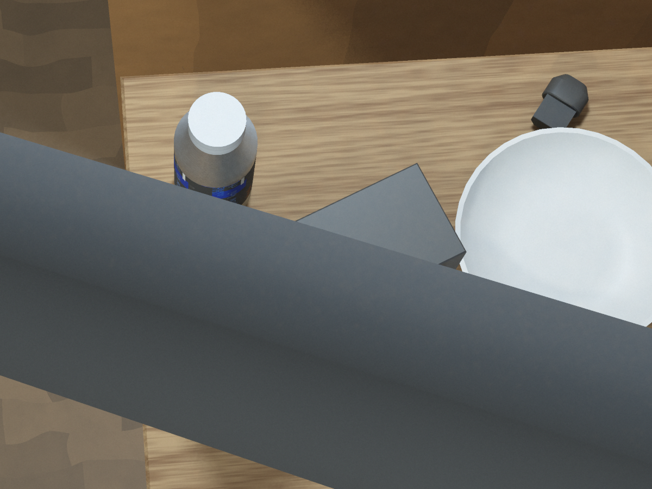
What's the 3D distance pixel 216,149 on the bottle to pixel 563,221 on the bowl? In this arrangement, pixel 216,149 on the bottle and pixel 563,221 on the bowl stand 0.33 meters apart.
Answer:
It comes to 0.33 meters.
